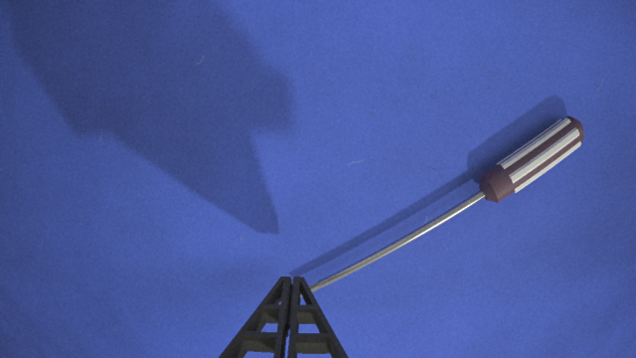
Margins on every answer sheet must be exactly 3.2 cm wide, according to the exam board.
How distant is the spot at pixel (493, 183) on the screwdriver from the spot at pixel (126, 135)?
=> Approx. 13.2 cm.
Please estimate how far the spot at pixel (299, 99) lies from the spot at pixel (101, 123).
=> Approx. 7.9 cm.
